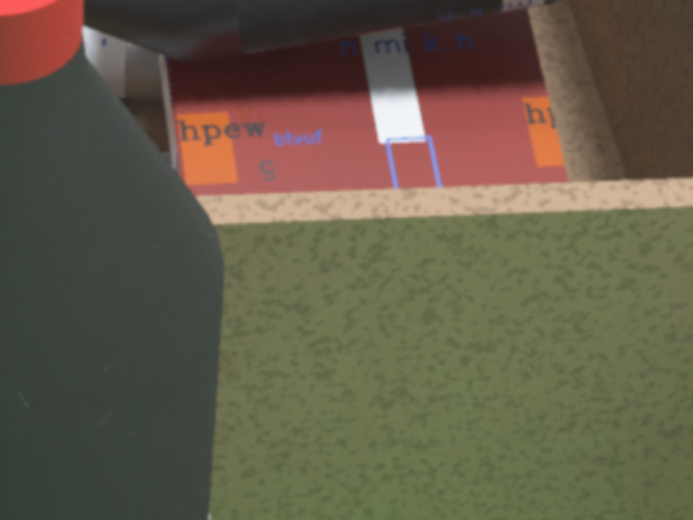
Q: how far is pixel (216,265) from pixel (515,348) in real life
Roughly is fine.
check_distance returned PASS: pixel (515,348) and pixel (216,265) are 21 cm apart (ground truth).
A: 21 cm.
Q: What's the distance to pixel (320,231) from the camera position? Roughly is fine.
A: 65 cm.
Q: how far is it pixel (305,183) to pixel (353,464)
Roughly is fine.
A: 13 cm.
